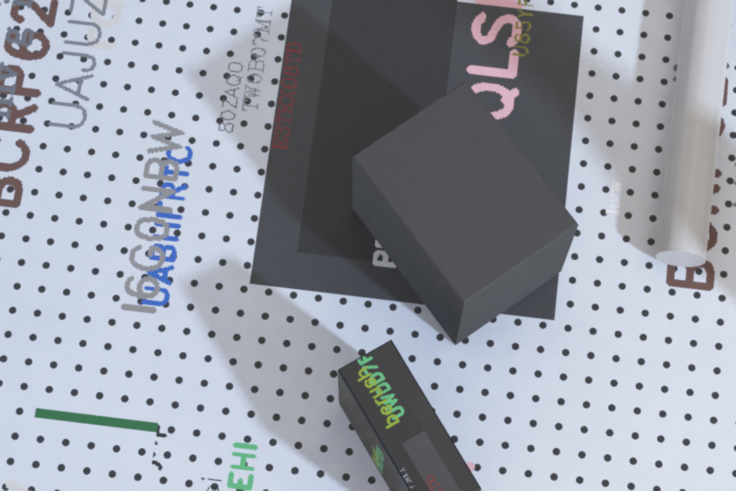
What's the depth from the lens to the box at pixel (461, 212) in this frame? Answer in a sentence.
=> Seen from the camera, the box at pixel (461, 212) lies at a depth of 870 millimeters.
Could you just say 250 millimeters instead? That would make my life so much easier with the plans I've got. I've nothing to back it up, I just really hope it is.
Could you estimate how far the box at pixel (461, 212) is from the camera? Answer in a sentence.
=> Seen from the camera, the box at pixel (461, 212) lies at a depth of 870 millimeters.
